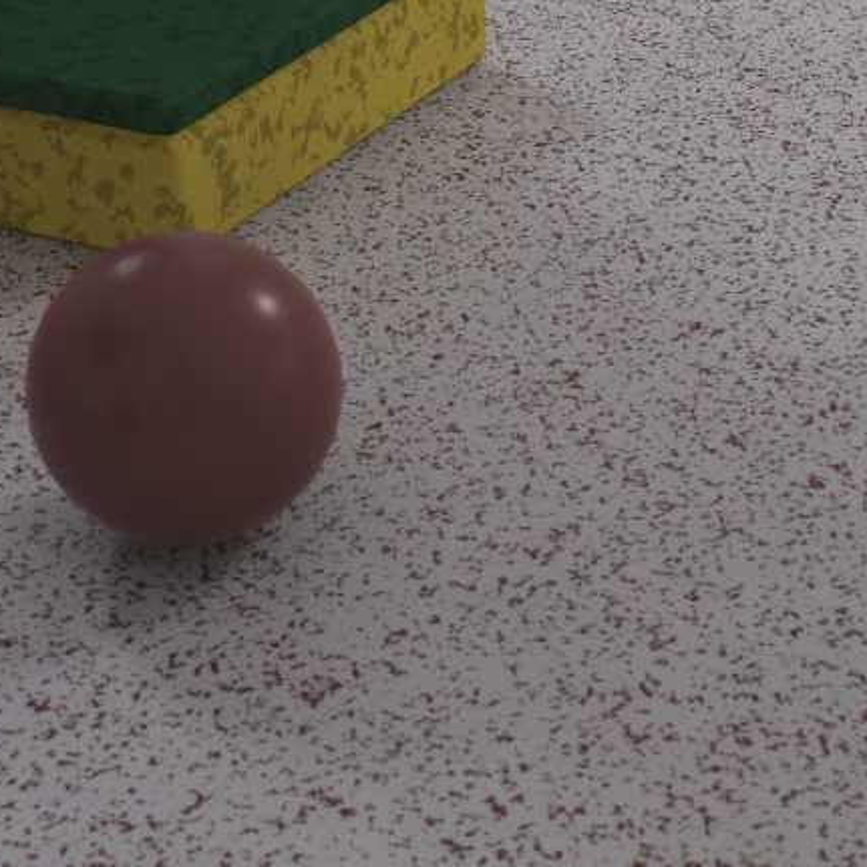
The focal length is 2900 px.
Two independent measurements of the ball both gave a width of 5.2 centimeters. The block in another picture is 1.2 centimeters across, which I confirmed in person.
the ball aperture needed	5.2 centimeters
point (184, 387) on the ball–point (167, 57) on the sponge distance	15.4 centimeters
